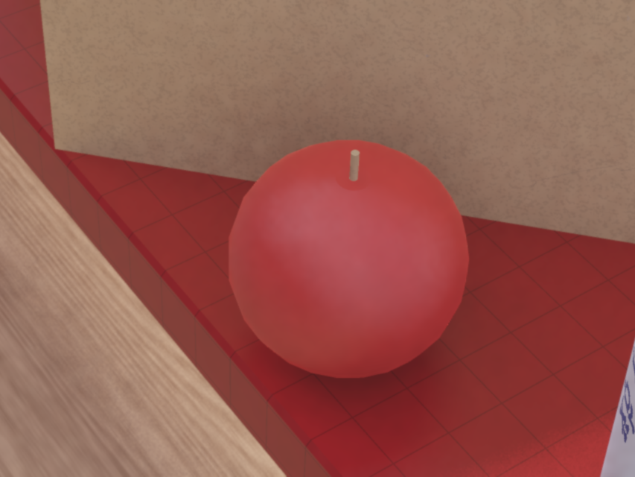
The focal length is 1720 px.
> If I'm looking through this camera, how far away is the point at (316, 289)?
approximately 0.497 m
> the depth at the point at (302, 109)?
approximately 0.576 m
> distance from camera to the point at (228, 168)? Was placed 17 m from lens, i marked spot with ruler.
Roughly 0.602 m. The 17 m figure must have the wrong number or unit.
